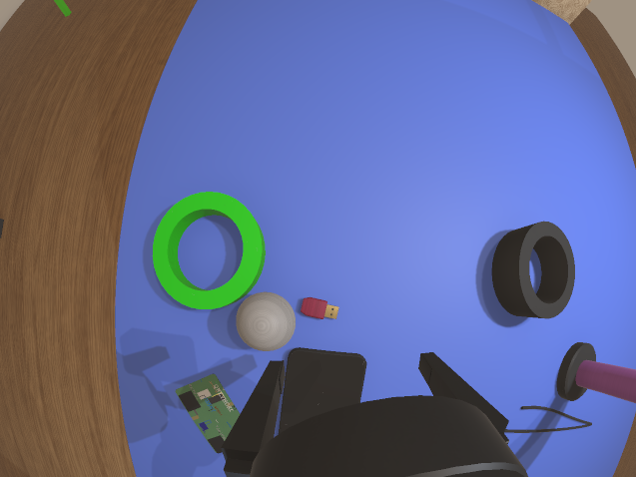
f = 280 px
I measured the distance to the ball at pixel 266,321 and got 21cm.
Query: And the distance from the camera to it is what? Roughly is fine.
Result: The camera is 21cm from the ball at pixel 266,321.
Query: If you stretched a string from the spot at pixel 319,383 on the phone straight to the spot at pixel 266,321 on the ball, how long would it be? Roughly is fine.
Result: 9cm
